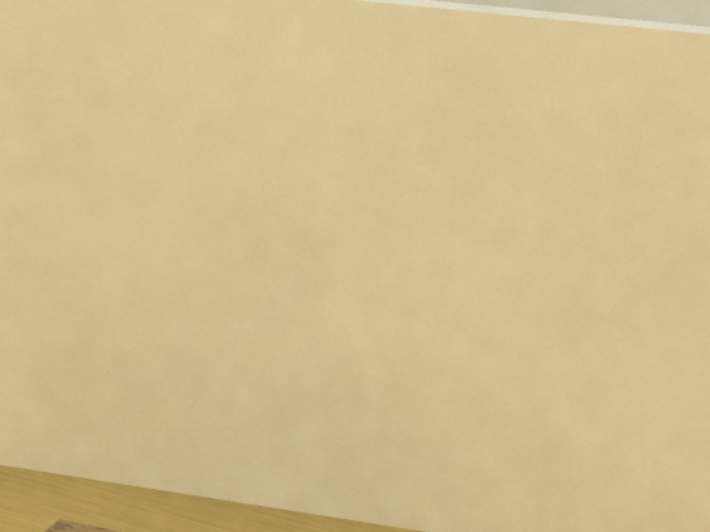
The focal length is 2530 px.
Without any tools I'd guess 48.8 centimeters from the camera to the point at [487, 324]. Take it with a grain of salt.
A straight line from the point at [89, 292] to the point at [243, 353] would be 7 centimeters long.
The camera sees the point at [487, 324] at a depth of 100.1 centimeters.
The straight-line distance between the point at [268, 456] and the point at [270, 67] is 16.7 centimeters.
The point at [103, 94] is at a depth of 101.8 centimeters.
